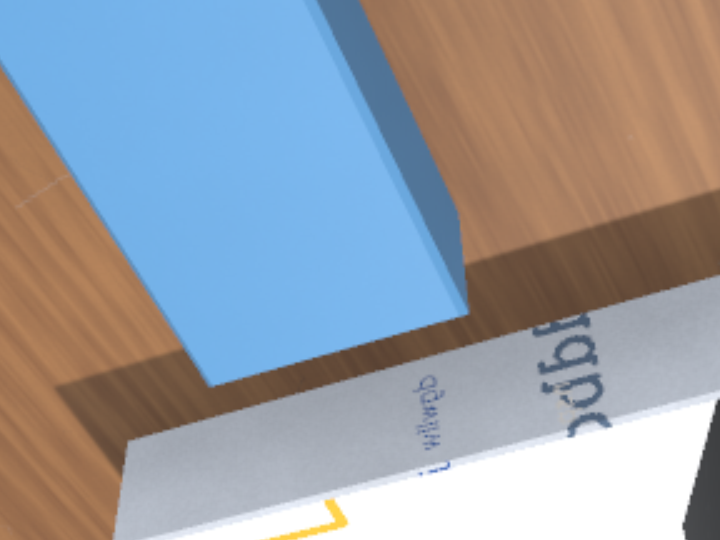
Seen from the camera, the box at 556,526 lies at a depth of 228 mm.
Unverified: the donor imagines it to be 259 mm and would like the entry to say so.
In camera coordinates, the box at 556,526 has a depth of 228 mm.
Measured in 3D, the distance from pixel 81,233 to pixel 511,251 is 65 mm.
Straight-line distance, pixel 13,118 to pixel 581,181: 82 mm.
